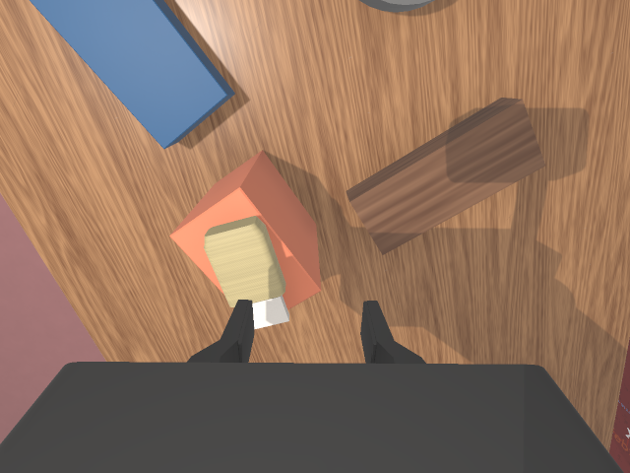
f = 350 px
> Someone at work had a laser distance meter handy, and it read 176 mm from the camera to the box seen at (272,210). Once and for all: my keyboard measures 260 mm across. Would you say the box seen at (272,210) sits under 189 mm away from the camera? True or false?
true
